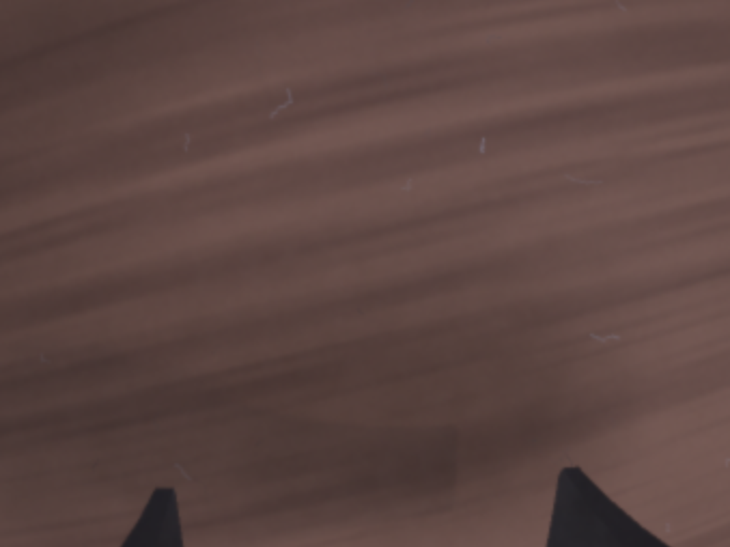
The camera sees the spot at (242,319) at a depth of 0.102 m.
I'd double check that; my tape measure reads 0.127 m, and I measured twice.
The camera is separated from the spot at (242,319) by 0.127 m.
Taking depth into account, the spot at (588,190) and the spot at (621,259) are 0.016 m apart.
